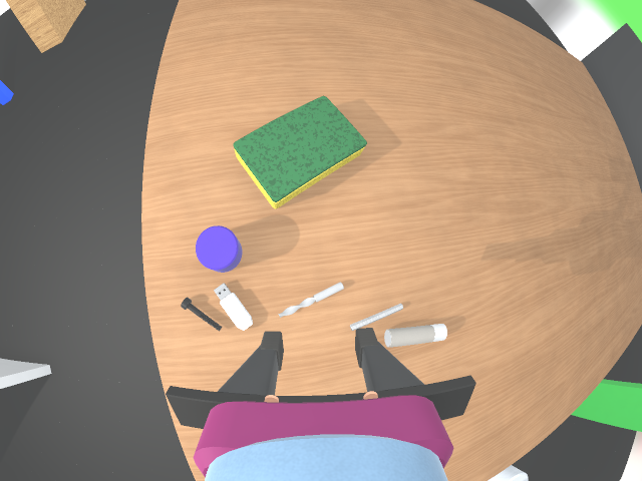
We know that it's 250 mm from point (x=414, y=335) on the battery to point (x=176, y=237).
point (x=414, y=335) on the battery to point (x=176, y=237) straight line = 250 mm
